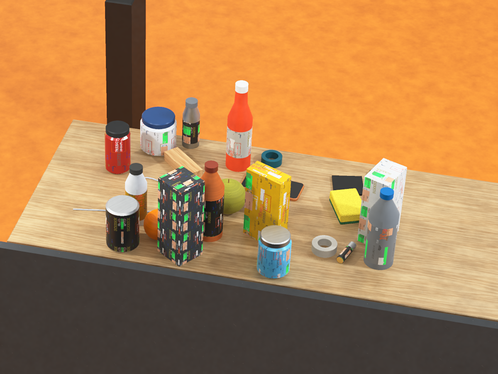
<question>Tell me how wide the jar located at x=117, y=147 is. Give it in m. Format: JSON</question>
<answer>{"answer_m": 0.06}</answer>
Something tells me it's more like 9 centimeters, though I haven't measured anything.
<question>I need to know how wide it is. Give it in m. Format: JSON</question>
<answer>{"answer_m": 0.06}</answer>
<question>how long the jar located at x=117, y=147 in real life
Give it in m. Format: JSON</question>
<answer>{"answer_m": 0.13}</answer>
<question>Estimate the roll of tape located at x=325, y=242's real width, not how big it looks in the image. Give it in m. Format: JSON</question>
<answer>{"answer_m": 0.06}</answer>
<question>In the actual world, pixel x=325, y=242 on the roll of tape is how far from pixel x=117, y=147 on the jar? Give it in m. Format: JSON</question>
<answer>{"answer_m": 0.55}</answer>
